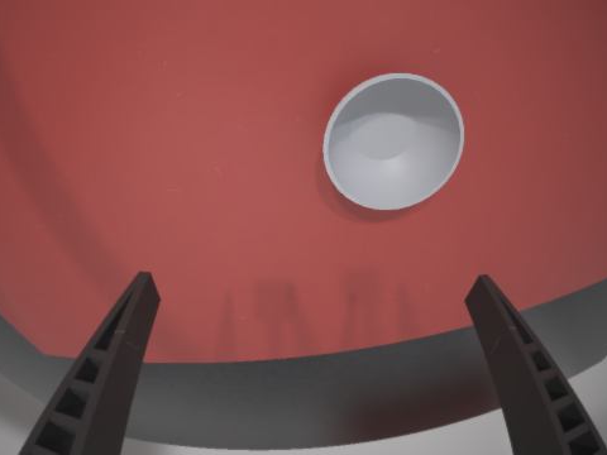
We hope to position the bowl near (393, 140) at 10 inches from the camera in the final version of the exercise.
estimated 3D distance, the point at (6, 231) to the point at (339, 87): 15.2 inches
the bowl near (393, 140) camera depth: 8.4 inches
